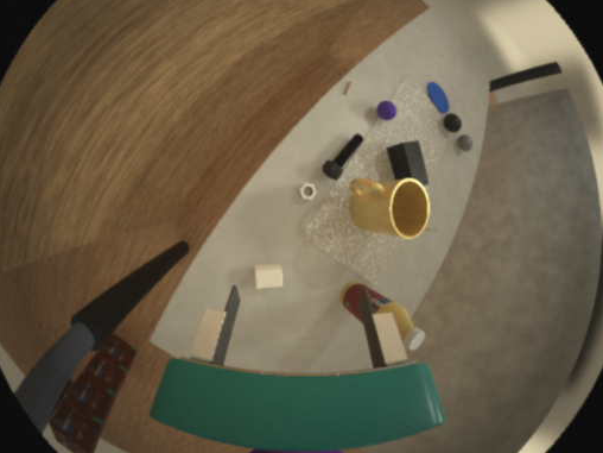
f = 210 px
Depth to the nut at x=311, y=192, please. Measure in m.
Approximately 0.344 meters.
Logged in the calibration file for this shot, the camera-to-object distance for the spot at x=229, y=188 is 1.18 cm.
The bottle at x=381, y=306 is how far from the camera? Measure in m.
Close to 0.285 meters.
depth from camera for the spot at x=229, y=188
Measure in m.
I think there's been a mix-up: it looks like 1.18 meters, not 1.18 cm.
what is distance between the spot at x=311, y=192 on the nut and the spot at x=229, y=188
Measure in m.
Looks like 0.964 meters.
